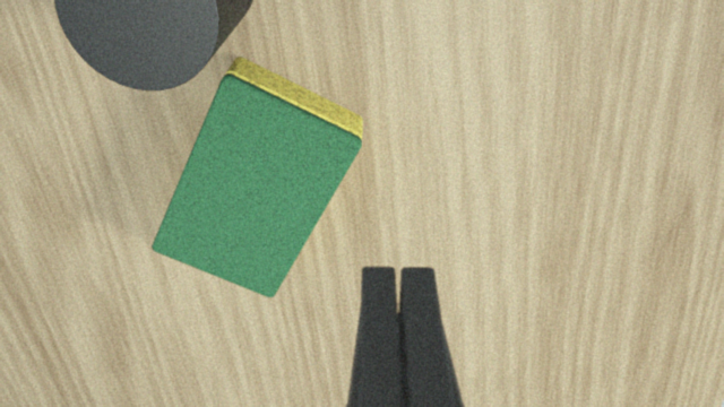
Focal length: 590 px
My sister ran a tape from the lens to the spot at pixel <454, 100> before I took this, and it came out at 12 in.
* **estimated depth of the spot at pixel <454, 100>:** 12 in.
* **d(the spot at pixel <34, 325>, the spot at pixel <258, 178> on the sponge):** 8.4 in.
